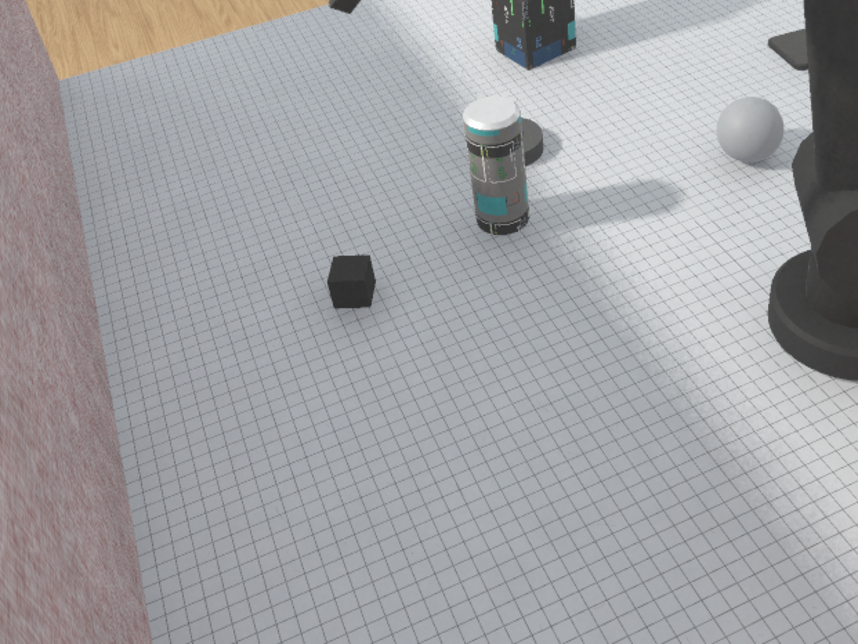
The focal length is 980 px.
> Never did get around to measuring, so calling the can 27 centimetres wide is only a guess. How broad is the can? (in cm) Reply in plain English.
The can measures 5 centimetres across.
